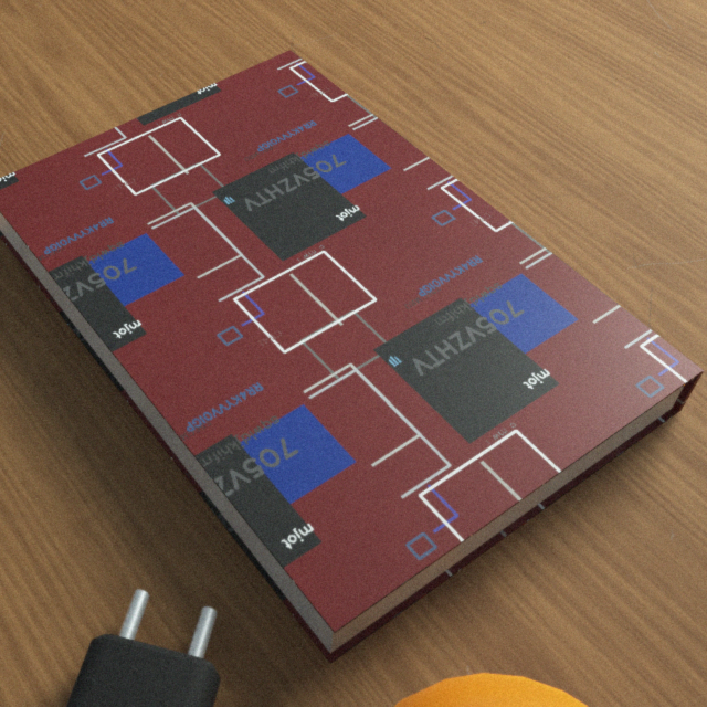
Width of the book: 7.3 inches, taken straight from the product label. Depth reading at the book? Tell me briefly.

Depth: 15.4 inches.

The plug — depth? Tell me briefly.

Depth: 12.4 inches.

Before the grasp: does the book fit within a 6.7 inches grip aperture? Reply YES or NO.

NO.

